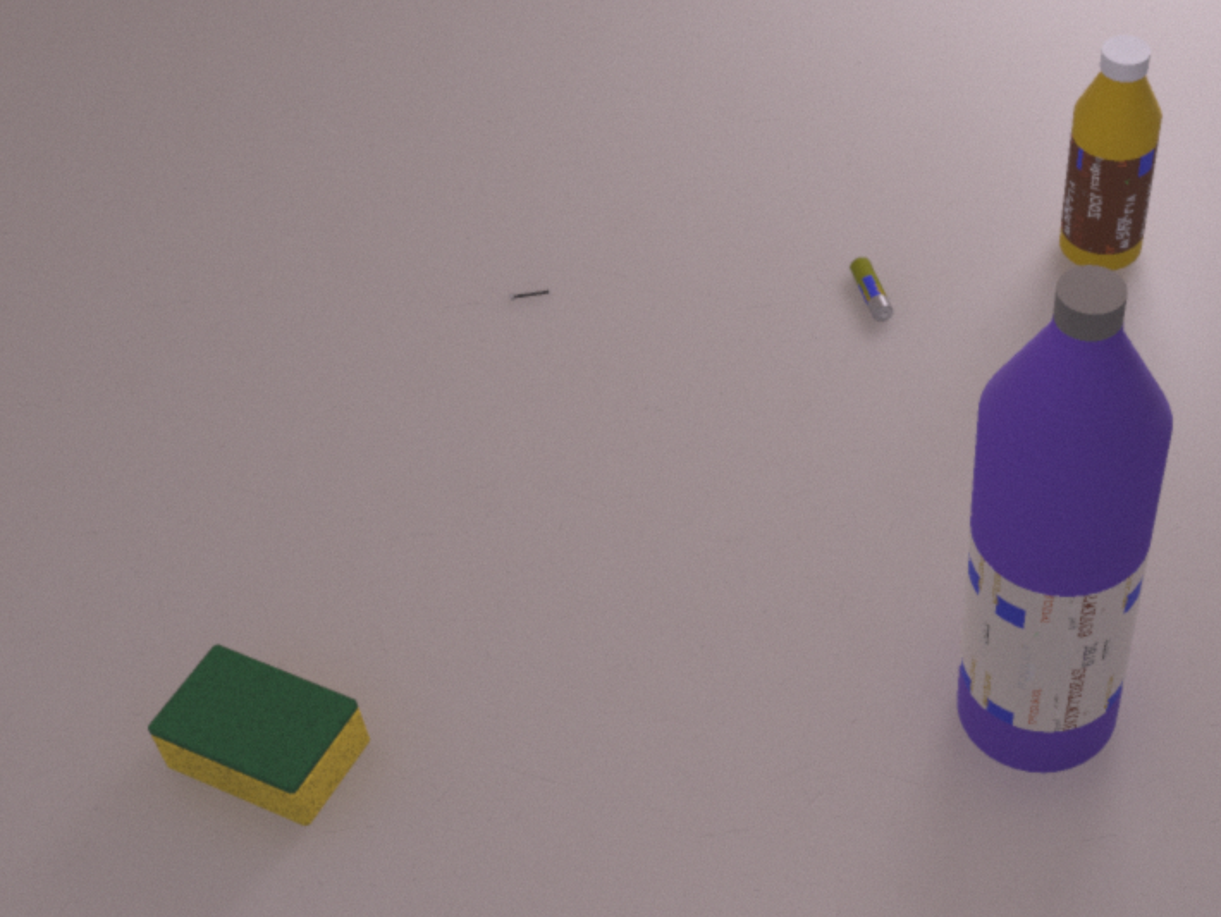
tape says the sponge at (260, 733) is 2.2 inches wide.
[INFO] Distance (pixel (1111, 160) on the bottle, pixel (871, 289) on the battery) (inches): 5.7
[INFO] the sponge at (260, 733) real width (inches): 2.2
